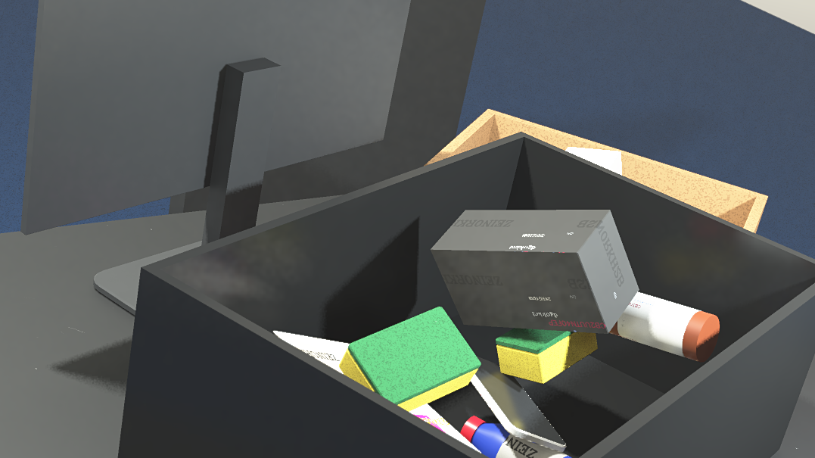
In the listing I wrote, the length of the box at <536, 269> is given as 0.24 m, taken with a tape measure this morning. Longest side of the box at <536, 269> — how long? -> It's 0.24 m long.
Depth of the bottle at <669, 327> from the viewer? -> Depth: 1.7 m.
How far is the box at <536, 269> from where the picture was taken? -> It's 1.68 m away.
